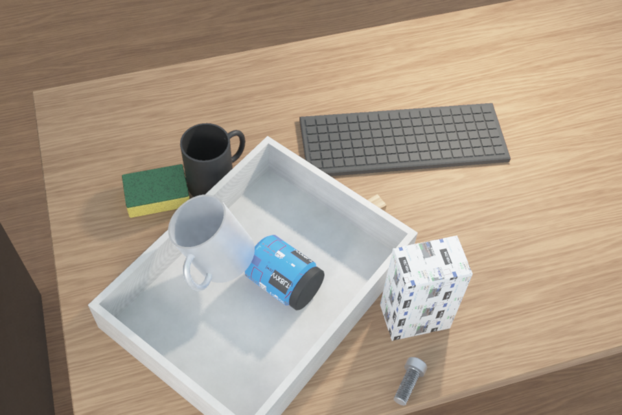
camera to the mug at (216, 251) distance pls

109.1 centimeters

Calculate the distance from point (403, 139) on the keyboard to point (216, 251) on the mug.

44.4 centimeters

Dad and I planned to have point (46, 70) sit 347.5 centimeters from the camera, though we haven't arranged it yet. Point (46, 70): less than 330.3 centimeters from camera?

Yes

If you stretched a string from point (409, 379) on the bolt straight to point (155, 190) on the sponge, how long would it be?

50.8 centimeters

